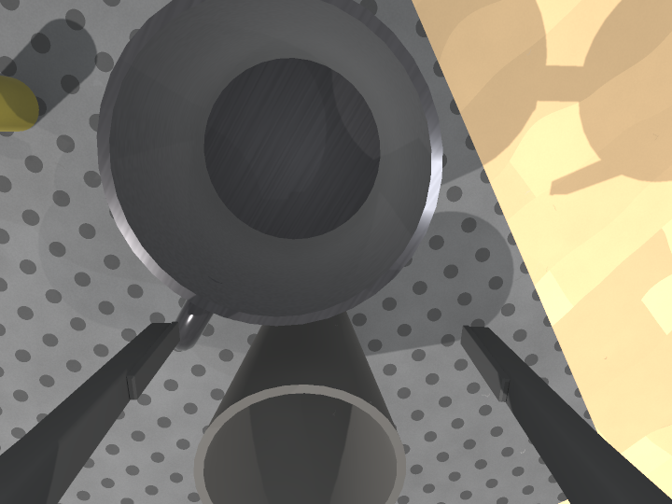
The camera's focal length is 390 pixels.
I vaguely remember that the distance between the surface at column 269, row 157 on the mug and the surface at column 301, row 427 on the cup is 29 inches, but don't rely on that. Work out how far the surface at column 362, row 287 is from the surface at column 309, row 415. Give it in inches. About 3.9 inches
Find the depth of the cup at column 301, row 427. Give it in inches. About 7 inches
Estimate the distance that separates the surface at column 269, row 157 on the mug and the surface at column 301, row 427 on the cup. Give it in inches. About 5 inches
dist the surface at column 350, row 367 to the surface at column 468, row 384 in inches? About 5.1 inches
